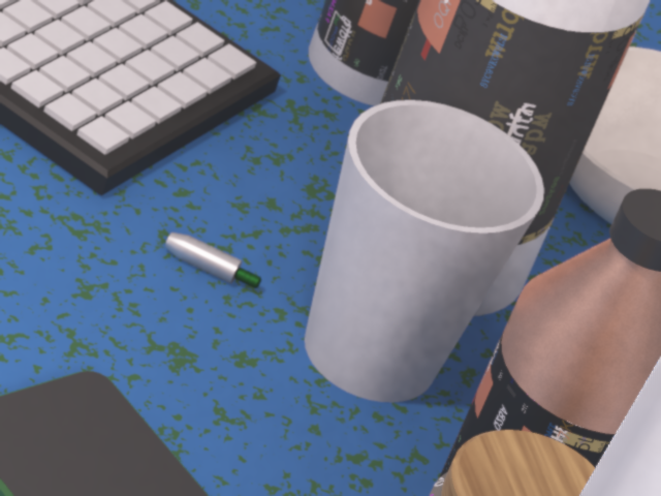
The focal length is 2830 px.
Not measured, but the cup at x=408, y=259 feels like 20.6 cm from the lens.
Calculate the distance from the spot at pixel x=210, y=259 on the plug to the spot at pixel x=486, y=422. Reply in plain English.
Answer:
Around 19.2 cm, point to point.
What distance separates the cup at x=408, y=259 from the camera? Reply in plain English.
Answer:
The depth is 110.5 cm.
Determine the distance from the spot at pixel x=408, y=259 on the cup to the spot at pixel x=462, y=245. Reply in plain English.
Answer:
That's roughly 2.3 cm.
